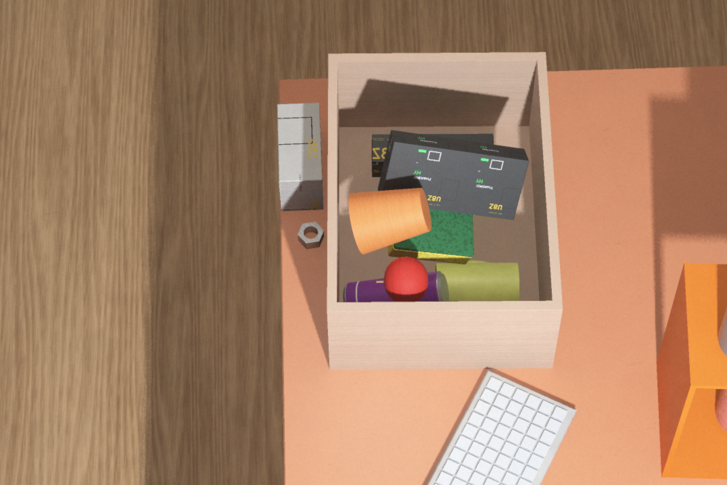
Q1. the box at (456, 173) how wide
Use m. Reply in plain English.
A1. 0.1 m wide.

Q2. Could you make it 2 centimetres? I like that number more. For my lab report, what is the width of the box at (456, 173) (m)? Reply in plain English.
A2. 0.1 m wide.

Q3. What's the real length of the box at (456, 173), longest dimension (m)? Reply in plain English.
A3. My estimate is 0.19 m.

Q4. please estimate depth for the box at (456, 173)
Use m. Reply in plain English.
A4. Close to 2.57 m.

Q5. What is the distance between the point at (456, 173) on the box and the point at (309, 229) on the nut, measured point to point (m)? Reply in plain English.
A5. Roughly 0.26 m in a straight line.

